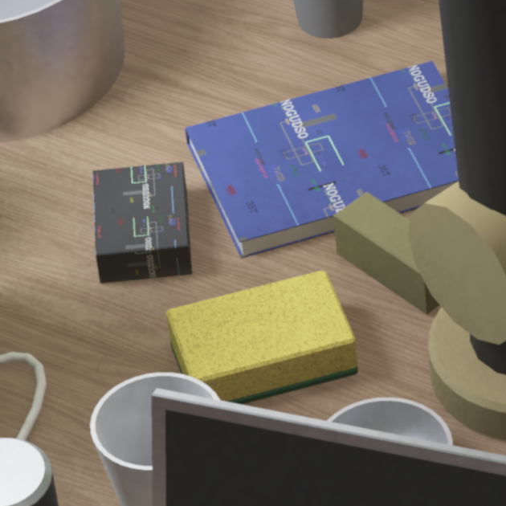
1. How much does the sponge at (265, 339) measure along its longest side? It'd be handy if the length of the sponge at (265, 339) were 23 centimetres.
Around 12 centimetres.
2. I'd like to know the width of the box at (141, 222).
Around 7 centimetres.
